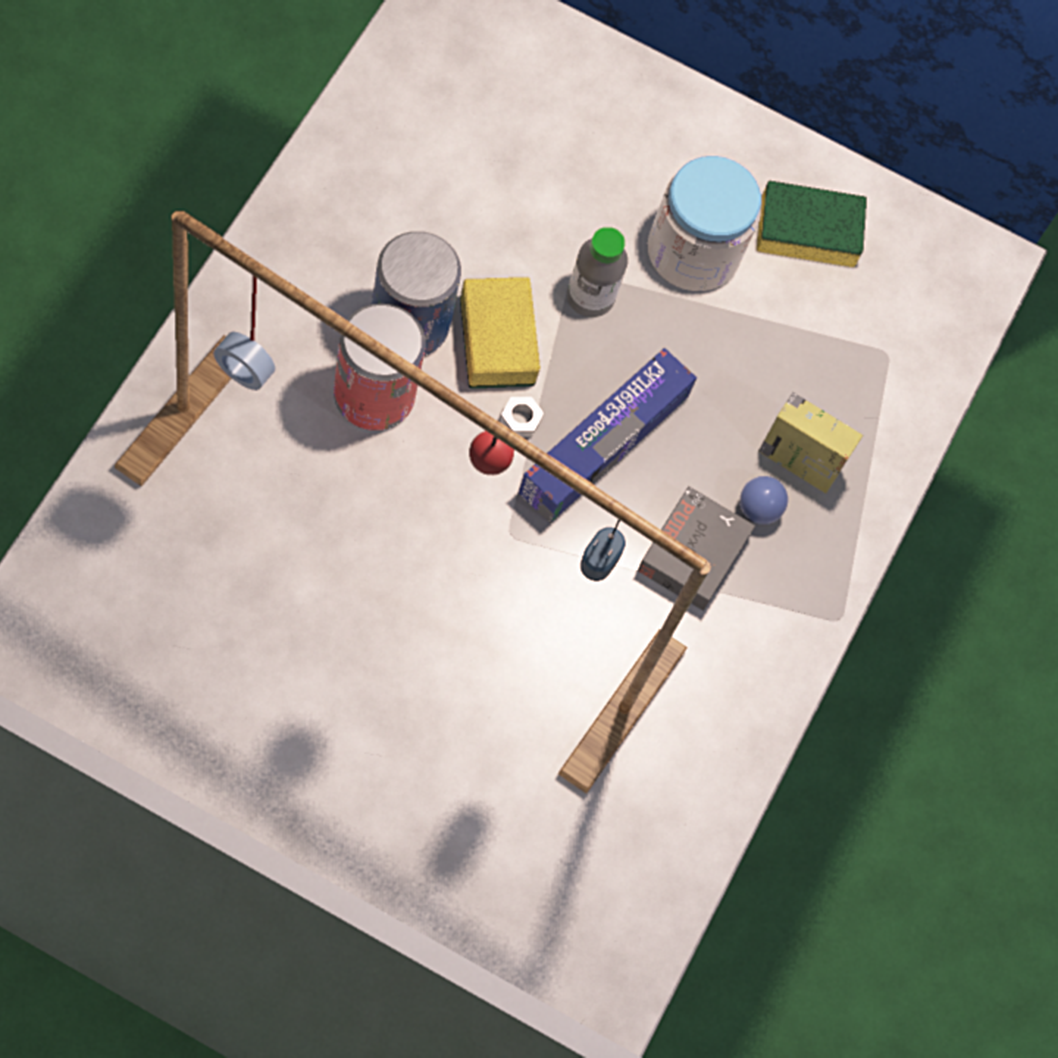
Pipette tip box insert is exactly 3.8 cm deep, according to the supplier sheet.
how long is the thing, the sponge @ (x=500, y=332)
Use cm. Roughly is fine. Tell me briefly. Approximately 10 cm.
